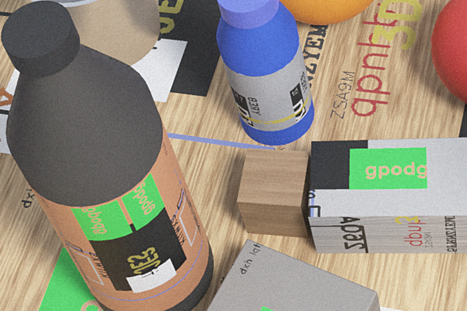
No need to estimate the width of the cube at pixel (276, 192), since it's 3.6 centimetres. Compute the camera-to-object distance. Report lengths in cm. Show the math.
Actual span ≈ 3.6 cm (as stated)
Edge pixels: (239, 190), (308, 194)
Span in pixels = sqrt((308 - 239)^2 + (194 - 190)^2) = 69 px
Focal length ≈ 1180 px
Depth = focal length * actual span / span in pixels = 1180 * 3.6 / 69 = 61.6 cm
